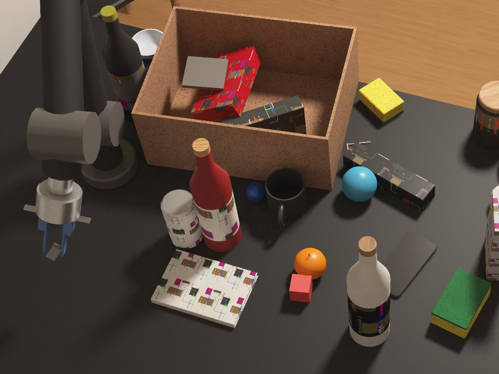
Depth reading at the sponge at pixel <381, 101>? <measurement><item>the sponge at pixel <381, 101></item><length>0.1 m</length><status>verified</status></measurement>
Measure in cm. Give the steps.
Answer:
True span = 10.0 cm (from the question)
Edge pixels: (365, 85), (396, 115)
Span in pixels = sqrt((396 - 365)^2 + (115 - 85)^2) = 43 px
Focal length: about 1020 px
Distance = focal length * true span / span in pixels = 1020 * 10.0 / 43 = 237.2 cm
